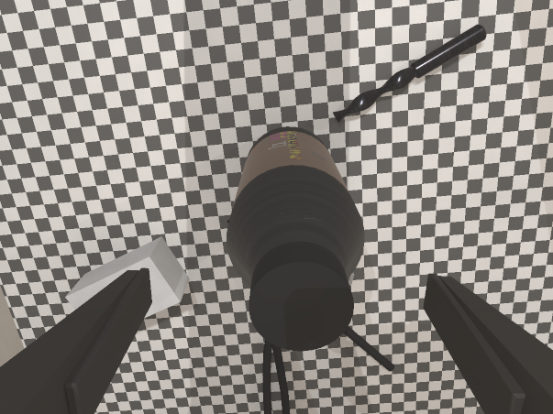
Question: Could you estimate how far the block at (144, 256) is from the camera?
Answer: 10 inches

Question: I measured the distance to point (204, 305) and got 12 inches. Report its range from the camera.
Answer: 12 inches

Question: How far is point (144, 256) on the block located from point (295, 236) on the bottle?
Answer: 6.1 inches

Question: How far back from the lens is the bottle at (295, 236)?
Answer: 5.5 inches

